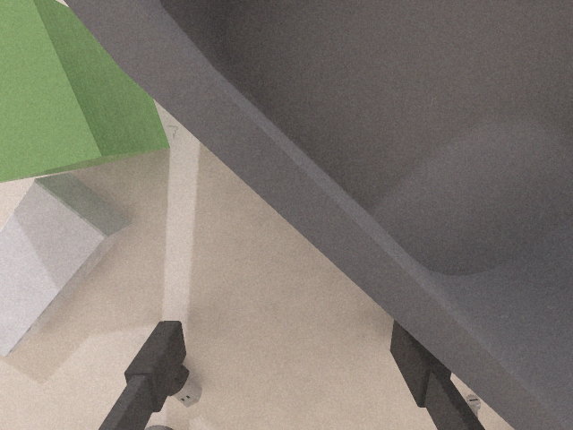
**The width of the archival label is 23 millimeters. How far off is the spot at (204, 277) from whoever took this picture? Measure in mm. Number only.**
114

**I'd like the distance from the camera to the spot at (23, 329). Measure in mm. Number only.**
108

